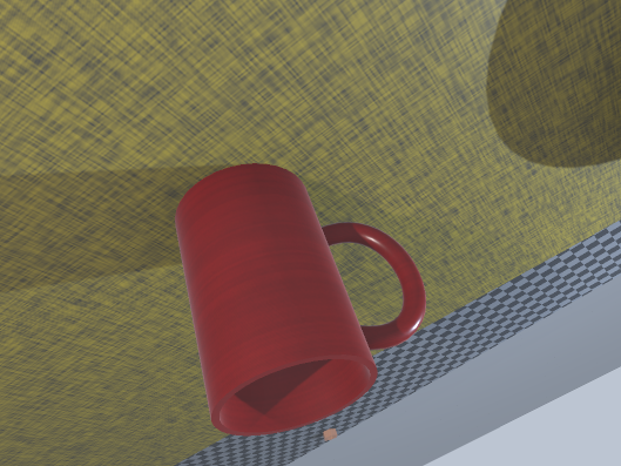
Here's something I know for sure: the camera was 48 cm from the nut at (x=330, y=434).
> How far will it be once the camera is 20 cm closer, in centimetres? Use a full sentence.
Going by the figure you gave, it's 28 cm.
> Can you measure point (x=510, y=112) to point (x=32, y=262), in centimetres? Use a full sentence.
From point (x=510, y=112) to point (x=32, y=262) it is 20.5 cm.
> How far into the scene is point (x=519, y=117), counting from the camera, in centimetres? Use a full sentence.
The camera is separated from point (x=519, y=117) by 23.5 cm.
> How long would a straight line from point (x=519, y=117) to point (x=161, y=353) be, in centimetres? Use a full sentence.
A straight line from point (x=519, y=117) to point (x=161, y=353) would be 21.7 cm long.
